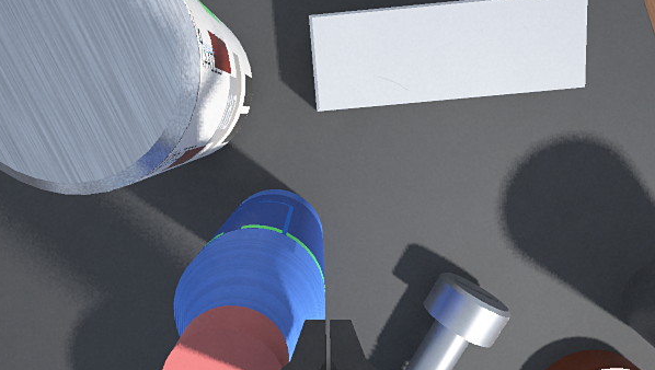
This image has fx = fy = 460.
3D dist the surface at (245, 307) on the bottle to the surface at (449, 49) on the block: 14 cm.
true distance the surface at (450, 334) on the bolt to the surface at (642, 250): 12 cm.
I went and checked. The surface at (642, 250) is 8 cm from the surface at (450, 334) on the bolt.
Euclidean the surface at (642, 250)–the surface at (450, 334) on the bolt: 8 cm.
